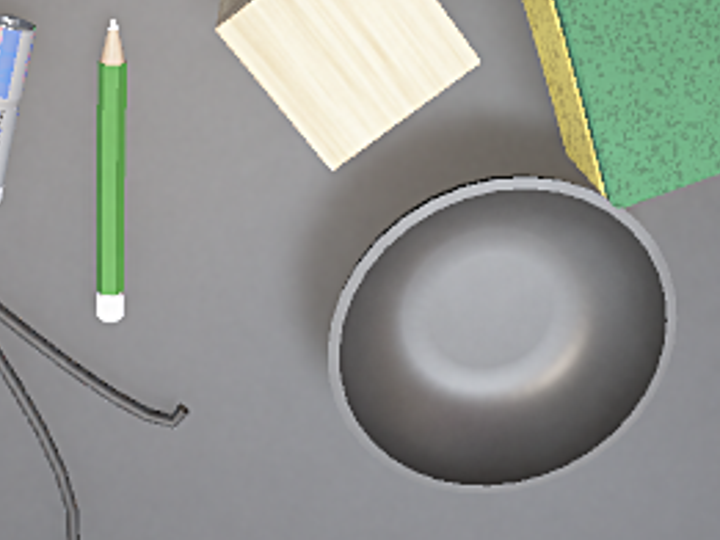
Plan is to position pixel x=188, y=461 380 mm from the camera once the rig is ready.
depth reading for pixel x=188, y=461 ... 313 mm
